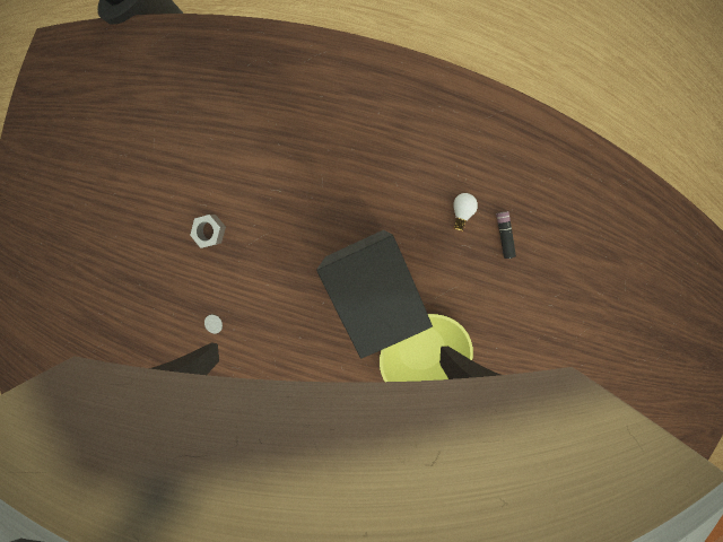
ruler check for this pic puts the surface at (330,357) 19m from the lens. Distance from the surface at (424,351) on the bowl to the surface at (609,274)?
0.271m

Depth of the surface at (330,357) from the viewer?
19m can't be right. It looks like about 0.369m.

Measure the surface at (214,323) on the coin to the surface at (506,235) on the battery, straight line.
0.339m

